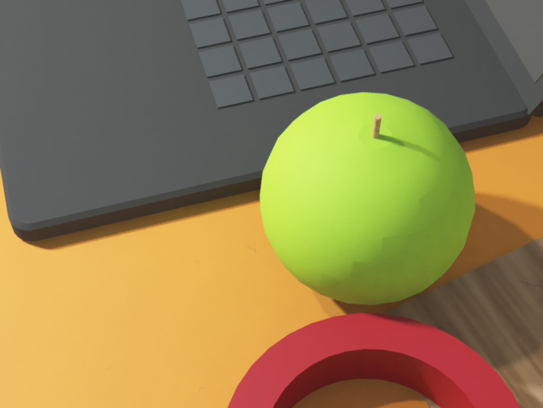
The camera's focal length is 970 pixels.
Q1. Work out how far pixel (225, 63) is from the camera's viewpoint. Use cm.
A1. Pixel (225, 63) sits about 44.1 cm away.

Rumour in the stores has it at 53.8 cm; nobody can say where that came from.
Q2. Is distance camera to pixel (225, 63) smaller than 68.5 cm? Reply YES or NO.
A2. YES.

